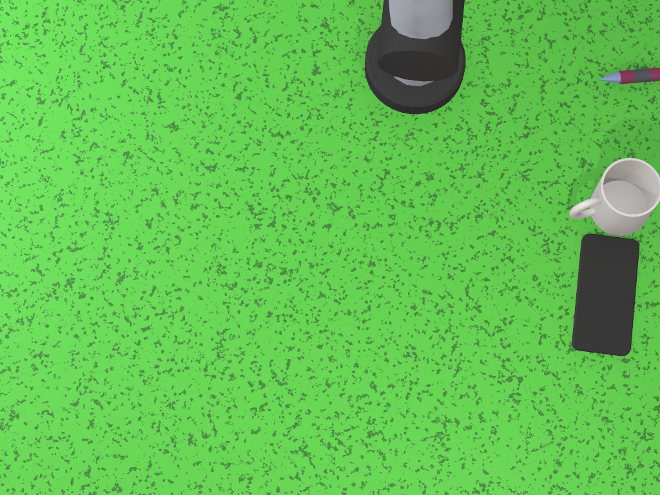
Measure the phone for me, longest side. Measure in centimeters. 15 centimeters
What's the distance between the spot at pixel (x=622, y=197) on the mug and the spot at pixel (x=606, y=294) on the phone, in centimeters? 13 centimeters
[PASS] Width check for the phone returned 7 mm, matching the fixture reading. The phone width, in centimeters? Roughly 7 centimeters. The 7 mm figure must have the wrong number or unit.
